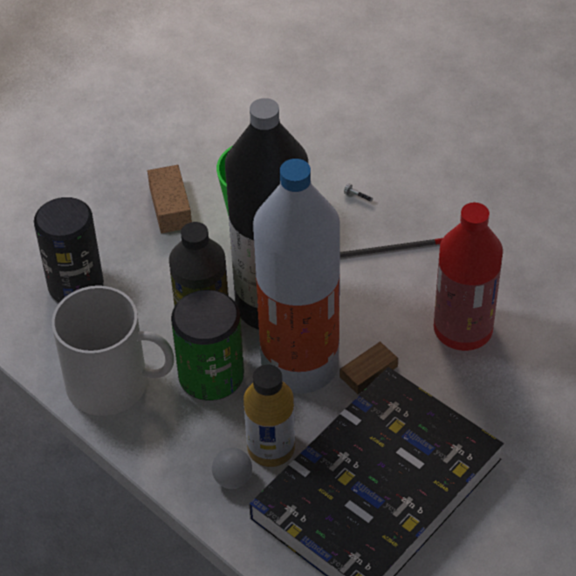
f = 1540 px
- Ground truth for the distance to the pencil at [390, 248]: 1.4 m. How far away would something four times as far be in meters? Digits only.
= 5.6
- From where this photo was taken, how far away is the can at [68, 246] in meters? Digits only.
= 1.31
